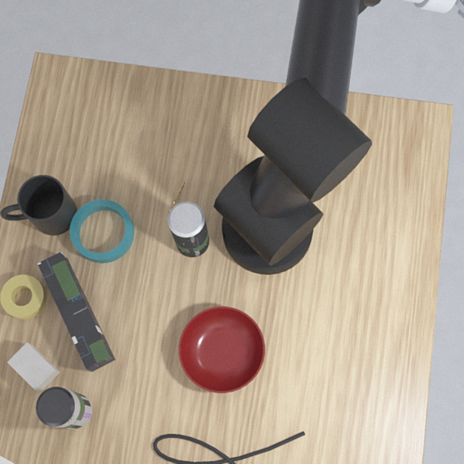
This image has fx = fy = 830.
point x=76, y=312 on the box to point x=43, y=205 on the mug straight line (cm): 19.8
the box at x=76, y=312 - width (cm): 4.4
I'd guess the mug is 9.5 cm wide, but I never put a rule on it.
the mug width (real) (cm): 9
